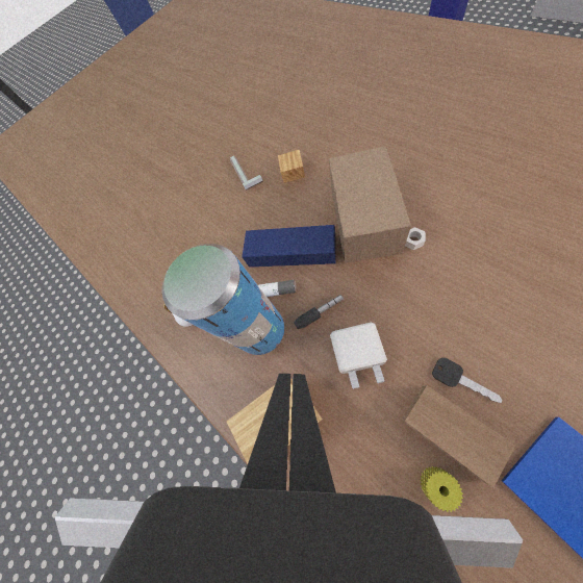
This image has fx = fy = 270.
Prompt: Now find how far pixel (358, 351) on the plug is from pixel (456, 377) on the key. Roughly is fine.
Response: 9 cm

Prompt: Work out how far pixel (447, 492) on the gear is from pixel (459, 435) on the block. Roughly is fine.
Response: 4 cm

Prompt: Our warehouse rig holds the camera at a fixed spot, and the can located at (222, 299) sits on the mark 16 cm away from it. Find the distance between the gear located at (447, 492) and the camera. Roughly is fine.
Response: 20 cm

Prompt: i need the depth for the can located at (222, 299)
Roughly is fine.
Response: 16 cm

